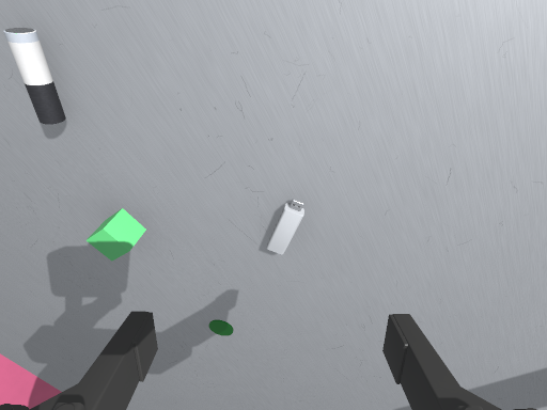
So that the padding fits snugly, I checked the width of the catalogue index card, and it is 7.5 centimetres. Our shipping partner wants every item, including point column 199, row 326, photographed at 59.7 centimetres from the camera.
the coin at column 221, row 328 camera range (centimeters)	31.8
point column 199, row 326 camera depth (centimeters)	32.8
